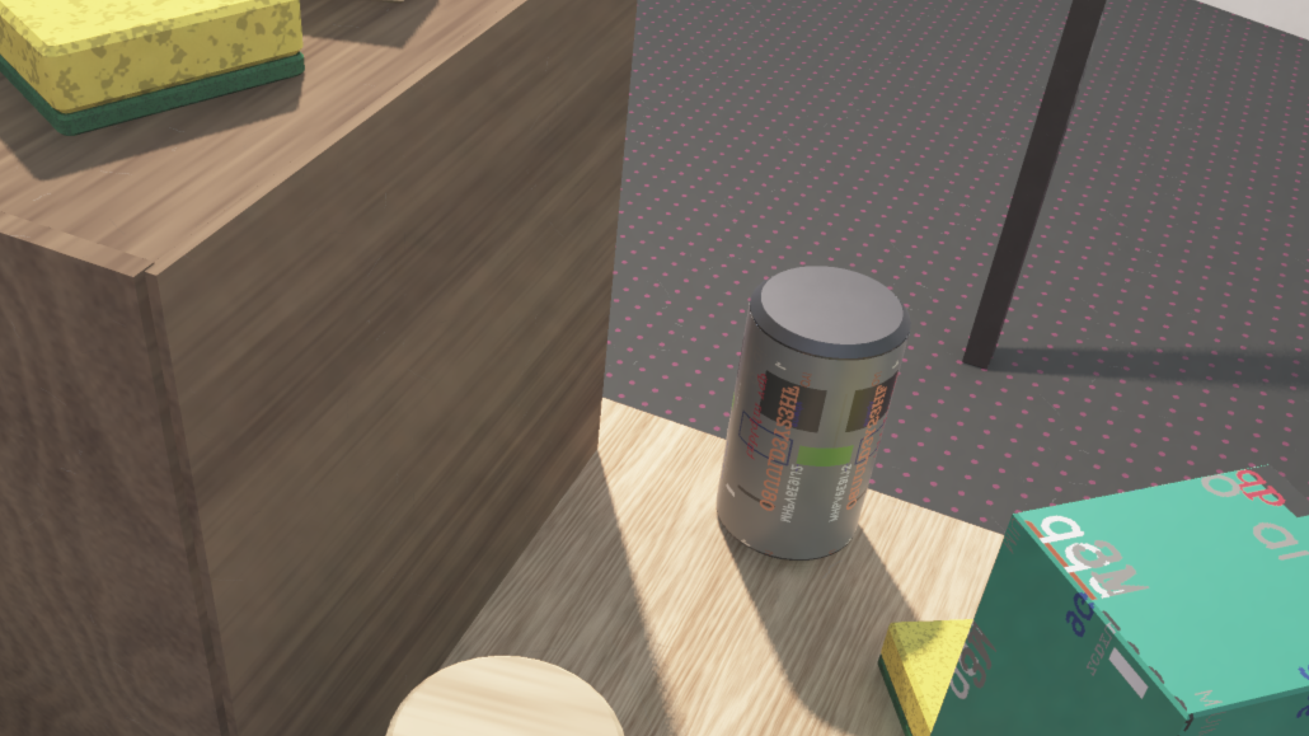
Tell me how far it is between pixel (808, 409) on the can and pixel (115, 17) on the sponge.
~31.8 centimeters.

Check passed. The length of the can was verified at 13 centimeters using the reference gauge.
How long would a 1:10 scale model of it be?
1.3 centimeters.

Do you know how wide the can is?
~6.2 centimeters.

